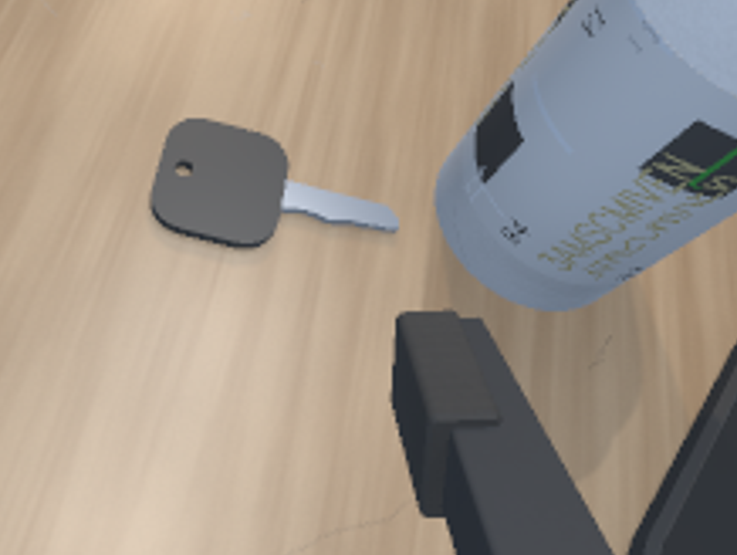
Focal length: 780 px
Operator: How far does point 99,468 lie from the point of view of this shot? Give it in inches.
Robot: 5.5
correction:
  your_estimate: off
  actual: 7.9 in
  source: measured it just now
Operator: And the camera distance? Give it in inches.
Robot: 7.9
